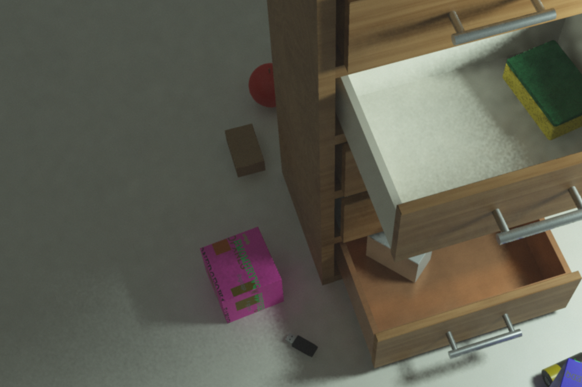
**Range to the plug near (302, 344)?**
130.2 cm

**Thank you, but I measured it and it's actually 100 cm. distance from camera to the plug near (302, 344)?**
100 cm

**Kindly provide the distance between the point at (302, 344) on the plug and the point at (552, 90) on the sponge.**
39.7 cm

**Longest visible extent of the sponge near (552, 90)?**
8 cm

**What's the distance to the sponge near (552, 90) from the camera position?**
77.4 cm

